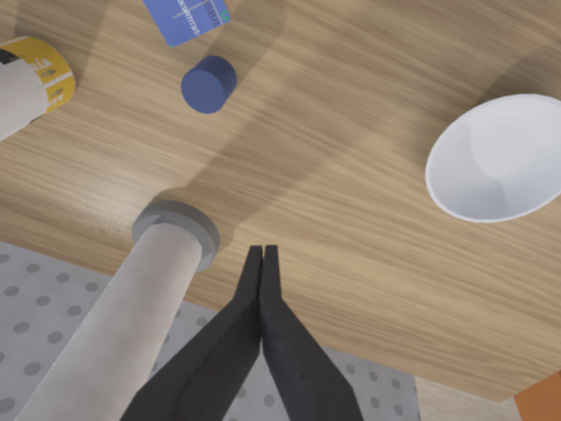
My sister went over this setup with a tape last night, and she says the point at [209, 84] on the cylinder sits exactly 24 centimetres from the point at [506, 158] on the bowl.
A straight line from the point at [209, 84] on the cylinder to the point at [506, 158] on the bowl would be 24 centimetres long.
